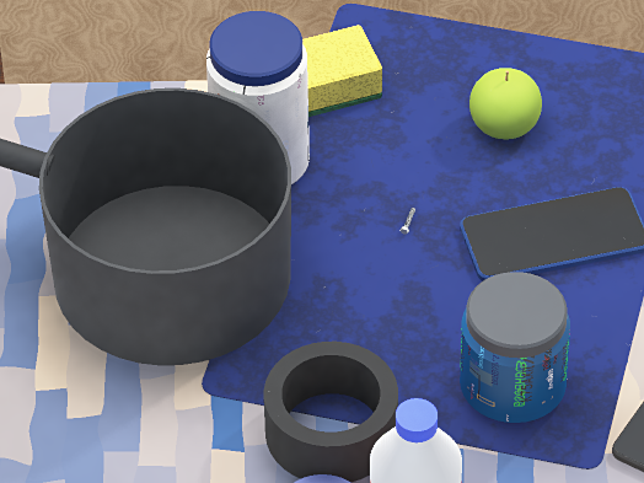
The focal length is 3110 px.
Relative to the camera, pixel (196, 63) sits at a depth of 310 centimetres.
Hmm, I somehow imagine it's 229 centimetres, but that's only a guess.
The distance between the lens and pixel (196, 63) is 310 centimetres.
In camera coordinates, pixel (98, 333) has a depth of 247 centimetres.
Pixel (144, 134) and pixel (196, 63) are 56 centimetres apart.
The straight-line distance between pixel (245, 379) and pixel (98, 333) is 12 centimetres.
